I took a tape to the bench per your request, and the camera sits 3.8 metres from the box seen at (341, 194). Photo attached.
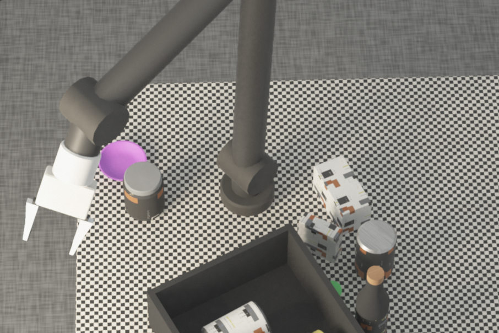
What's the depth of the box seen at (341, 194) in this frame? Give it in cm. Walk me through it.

Distance ≈ 380.0 cm (your figure)
Answer: 380.0 cm
